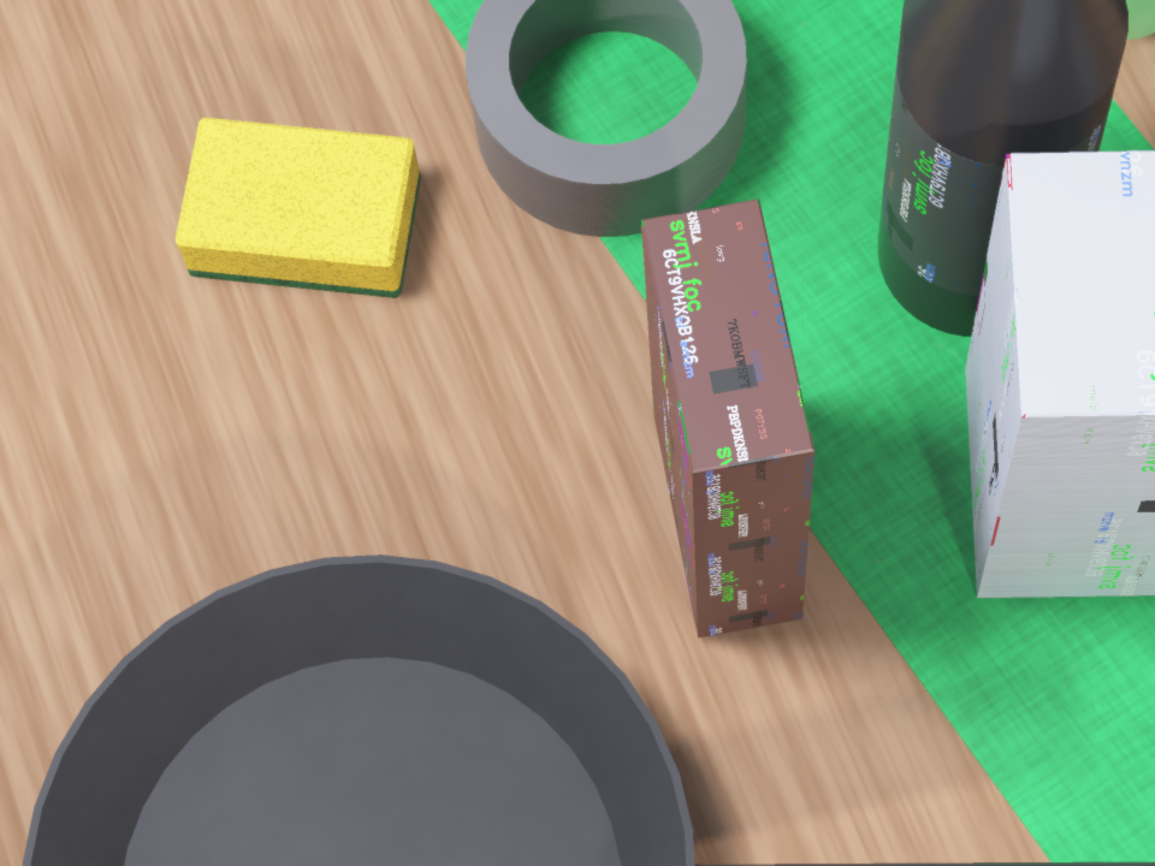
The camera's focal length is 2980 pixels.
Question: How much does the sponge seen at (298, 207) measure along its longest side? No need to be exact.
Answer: About 0.09 m.

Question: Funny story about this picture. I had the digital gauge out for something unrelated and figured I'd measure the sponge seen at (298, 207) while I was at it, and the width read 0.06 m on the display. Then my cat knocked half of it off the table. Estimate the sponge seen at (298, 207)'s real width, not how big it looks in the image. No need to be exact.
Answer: 0.06 m.

